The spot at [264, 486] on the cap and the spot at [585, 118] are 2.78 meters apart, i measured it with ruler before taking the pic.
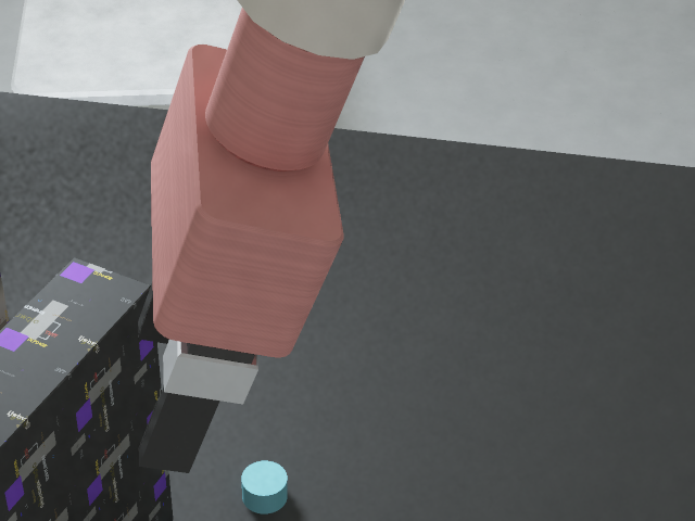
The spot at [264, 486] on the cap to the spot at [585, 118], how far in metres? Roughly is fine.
2.78
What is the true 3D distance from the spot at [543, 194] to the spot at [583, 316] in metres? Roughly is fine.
0.21
